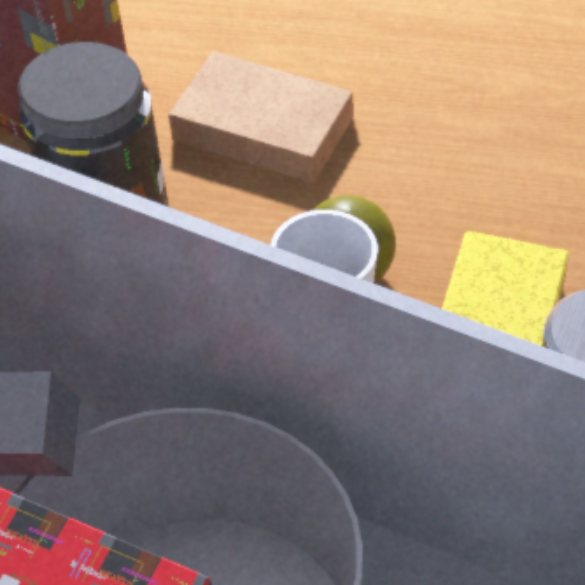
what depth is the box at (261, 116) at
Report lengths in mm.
1077

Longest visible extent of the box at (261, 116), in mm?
124

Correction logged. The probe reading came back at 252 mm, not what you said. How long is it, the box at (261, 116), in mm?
252

